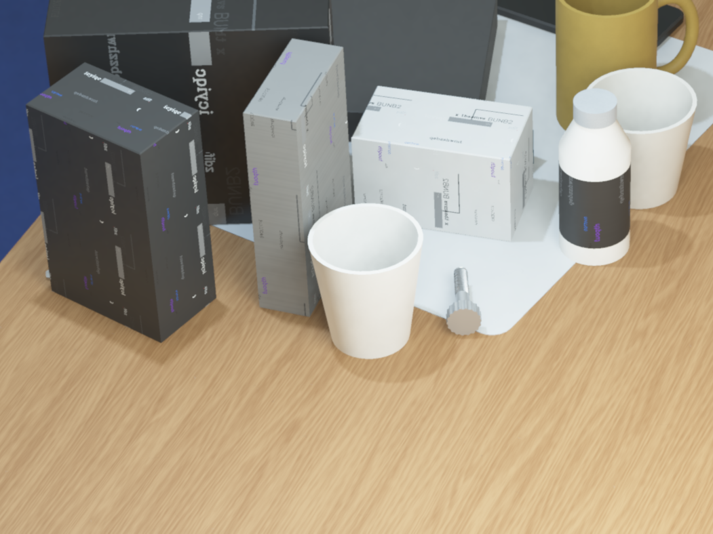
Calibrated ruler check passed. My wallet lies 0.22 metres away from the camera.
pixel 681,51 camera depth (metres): 2.24
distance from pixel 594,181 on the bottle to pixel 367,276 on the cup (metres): 0.19
